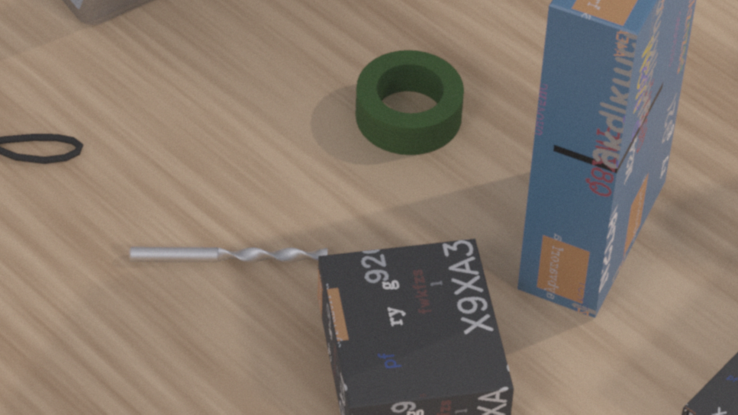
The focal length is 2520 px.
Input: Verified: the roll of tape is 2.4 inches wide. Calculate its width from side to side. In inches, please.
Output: I'll go with the given 2.4 inches.
